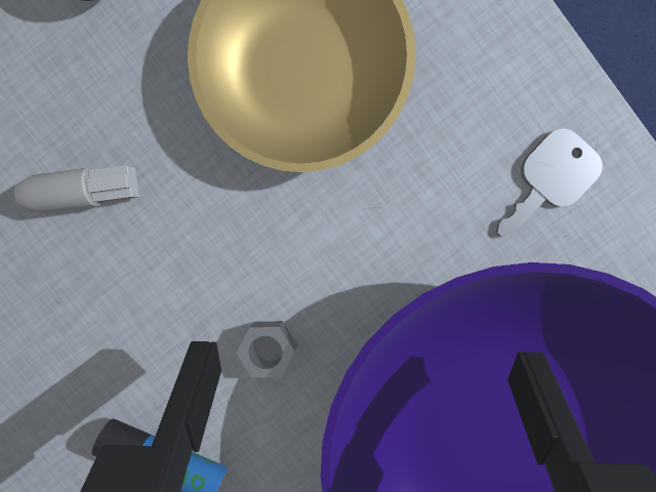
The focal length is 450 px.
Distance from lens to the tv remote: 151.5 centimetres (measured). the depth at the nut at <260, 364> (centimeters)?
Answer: 17.5
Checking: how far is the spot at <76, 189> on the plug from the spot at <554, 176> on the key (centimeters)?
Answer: 17.6
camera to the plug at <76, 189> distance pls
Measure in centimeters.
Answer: 16.5
